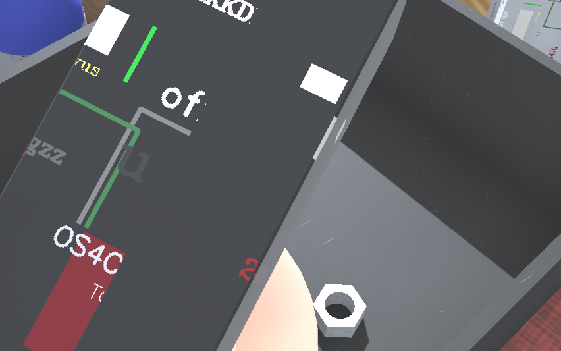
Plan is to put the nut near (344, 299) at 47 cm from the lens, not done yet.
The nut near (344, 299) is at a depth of 30.6 cm.
